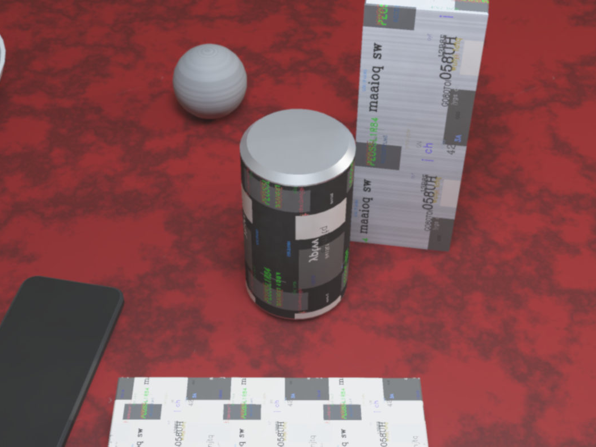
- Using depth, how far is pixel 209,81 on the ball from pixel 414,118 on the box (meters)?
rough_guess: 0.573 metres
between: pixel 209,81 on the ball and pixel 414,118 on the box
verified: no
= 0.195
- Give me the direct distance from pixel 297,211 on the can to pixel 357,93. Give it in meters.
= 0.262
